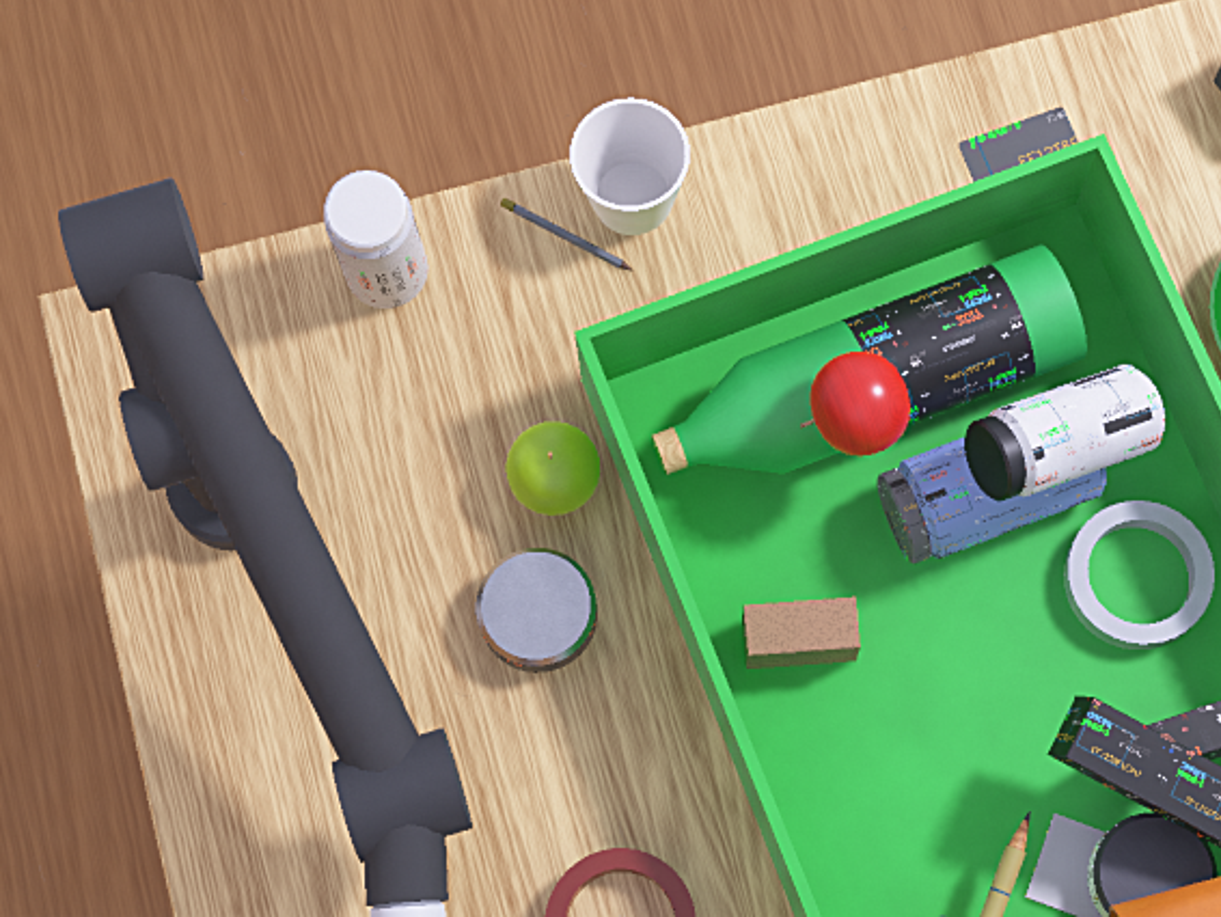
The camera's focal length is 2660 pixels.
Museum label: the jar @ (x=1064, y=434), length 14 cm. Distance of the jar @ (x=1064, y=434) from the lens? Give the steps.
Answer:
True size ≈ 14.0 cm (as stated)
Endpoints: (969, 467), (1160, 400)
Apparent size = sqrt((1160 - 969)^2 + (467 - 400)^2) = 202 px
Distance from the camera = focal length * true size / apparent size = 2660 * 14.0 / 202 = 184.4 cm
